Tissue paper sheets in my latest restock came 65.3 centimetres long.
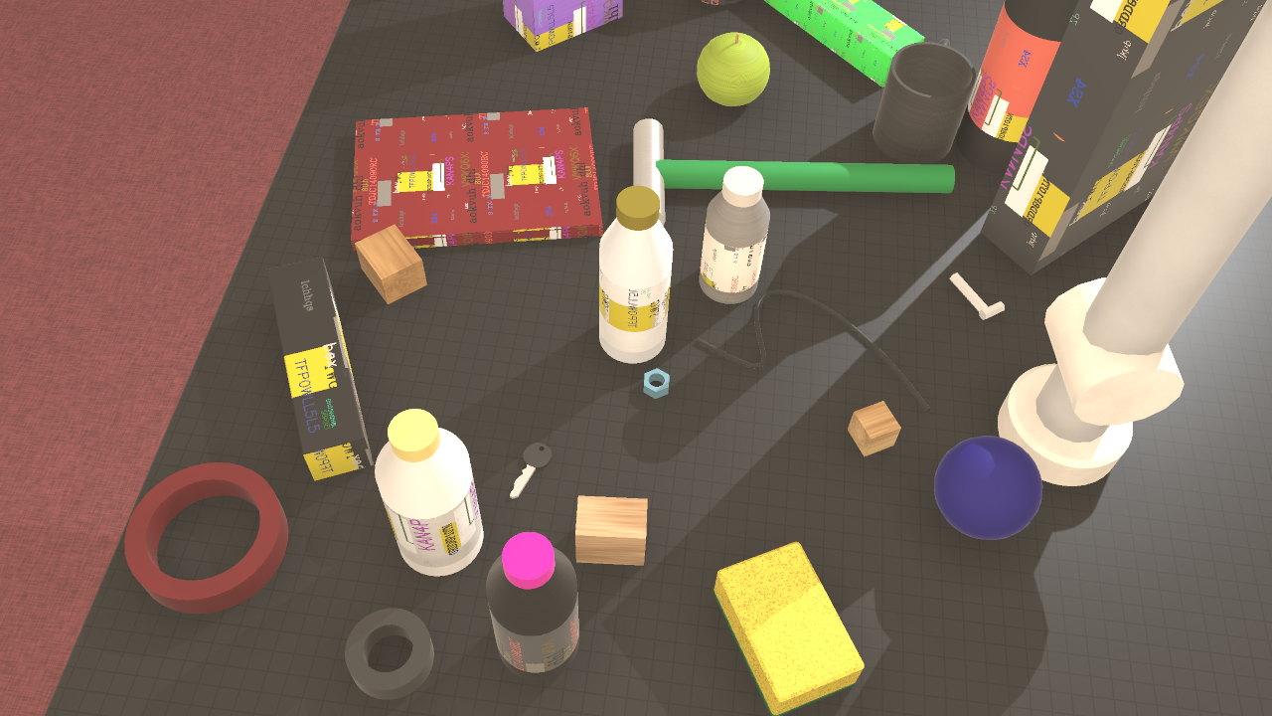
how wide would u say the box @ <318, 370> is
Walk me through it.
Distance: about 81.9 cm
Edge pixels: (287, 375), (349, 361)
Span in pixels = sqrt((349 - 287)^2 + (375 - 361)^2) = 64 px
Focal length: about 1110 px
Actual span = distance * span in pixels / focal length = 81.9 * 64 / 1110 = 4.7 cm
